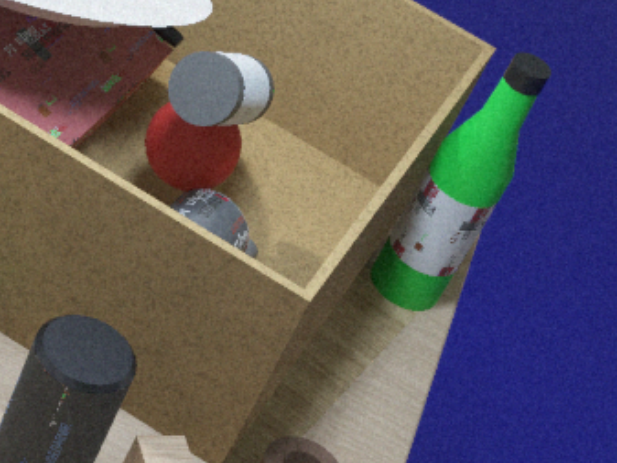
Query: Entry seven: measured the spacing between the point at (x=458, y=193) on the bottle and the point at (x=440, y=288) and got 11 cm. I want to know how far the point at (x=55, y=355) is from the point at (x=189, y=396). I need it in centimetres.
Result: Roughly 16.7 cm.
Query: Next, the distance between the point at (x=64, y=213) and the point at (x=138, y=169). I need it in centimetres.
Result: Roughly 29.2 cm.
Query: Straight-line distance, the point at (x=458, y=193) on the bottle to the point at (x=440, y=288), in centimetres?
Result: 11 cm.
